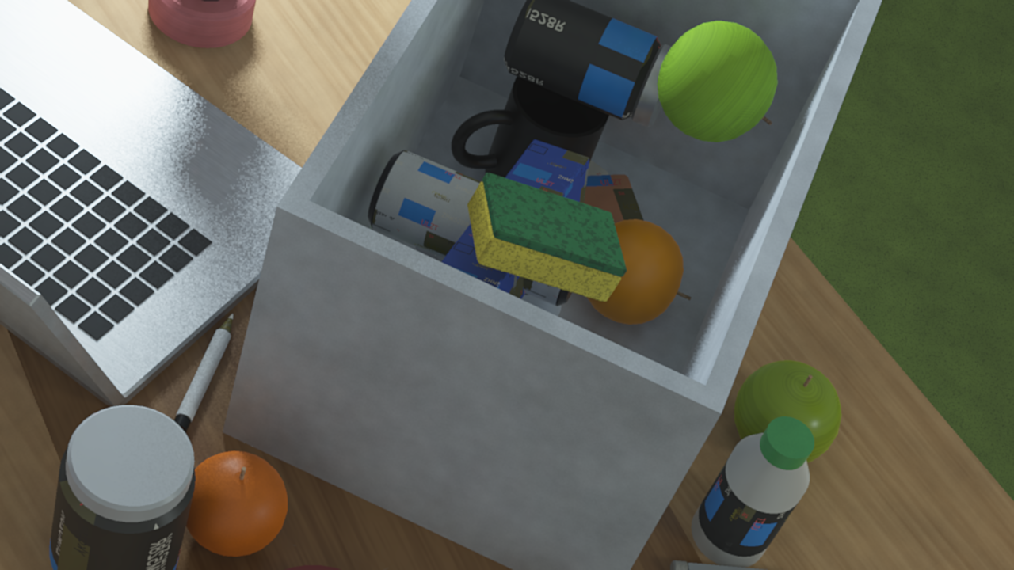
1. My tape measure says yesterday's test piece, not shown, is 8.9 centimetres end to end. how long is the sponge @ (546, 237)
9.5 centimetres
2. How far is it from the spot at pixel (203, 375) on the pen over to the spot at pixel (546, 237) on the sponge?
24.6 centimetres
